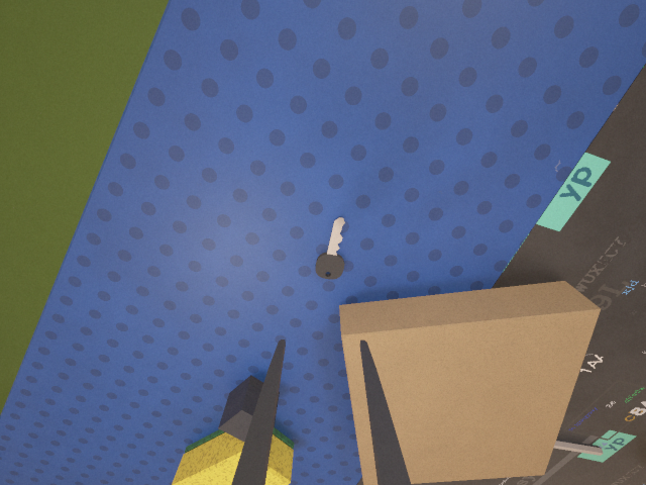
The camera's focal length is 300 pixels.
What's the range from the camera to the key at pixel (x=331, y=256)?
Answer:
0.202 m
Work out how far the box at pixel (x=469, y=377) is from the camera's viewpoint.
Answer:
0.211 m
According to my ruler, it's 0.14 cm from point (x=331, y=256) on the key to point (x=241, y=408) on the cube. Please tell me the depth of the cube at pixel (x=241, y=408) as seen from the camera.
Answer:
0.231 m
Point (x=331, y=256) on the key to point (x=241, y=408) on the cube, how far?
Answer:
About 0.14 m, going by the photo. Is 0.14 cm a typo?
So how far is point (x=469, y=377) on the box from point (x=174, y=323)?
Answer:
0.222 m
